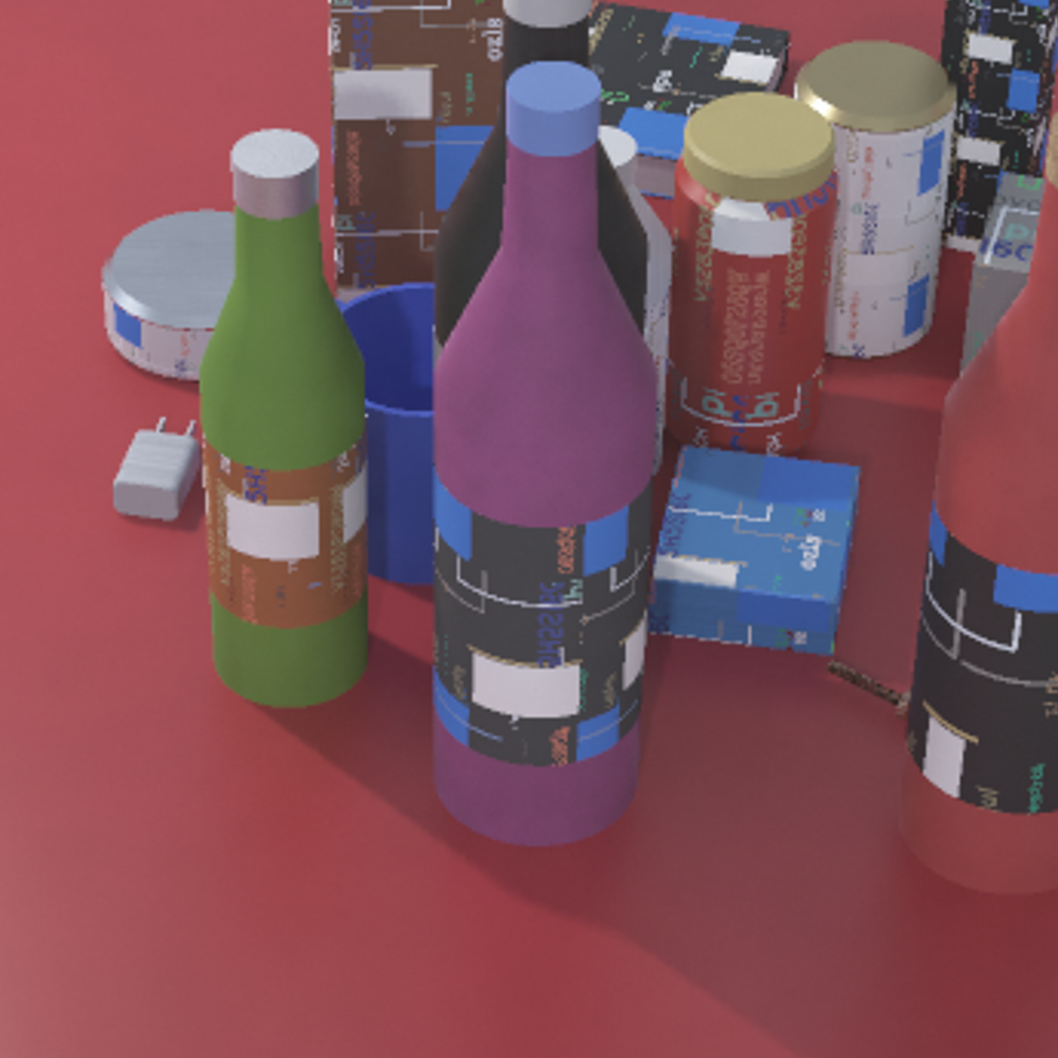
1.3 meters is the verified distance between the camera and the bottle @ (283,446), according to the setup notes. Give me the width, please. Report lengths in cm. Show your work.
Depth = 130.0 cm (from the question)
Endpoints: (204, 420), (363, 416)
Apparent size = sqrt((363 - 204)^2 + (420 - 416)^2) = 159 px
Focal length: about 3660 px
True size = depth * apparent size / focal length = 130.0 * 159 / 3660 = 5.6 cm
